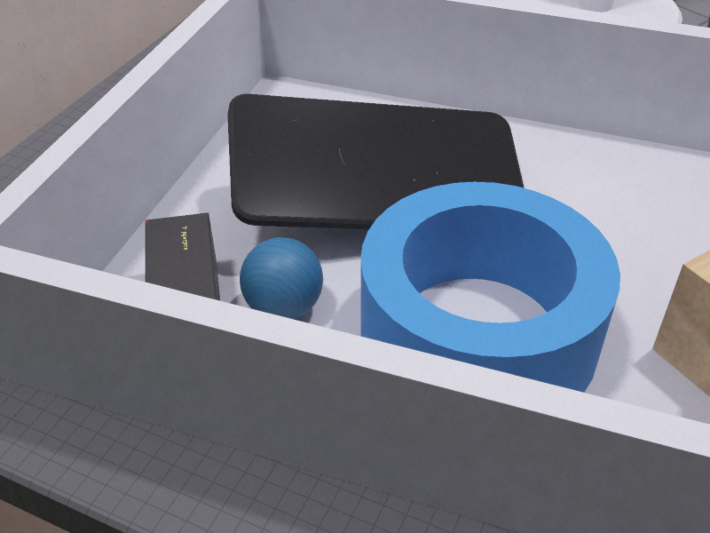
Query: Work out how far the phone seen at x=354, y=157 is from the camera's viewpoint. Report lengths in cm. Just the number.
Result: 43.6
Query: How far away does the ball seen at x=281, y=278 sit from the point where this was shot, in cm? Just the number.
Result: 37.5
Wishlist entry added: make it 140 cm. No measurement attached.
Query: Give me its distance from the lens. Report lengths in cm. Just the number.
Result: 37.5
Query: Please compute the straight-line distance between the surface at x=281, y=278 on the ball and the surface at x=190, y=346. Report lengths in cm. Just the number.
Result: 7.2
